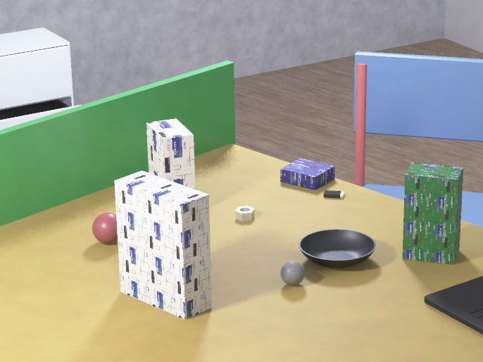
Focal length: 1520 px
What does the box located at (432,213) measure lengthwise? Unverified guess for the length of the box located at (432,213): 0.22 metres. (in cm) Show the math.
Depth ≈ 268.3 cm
Opposite edges: (429, 261), (434, 164)
Size in pixels = √((434 − 429)² + (261 − 164)²) = 97 px
Real size = depth × size in pixels / focal length = 268.3 × 97 / 1520 = 17.1 cm
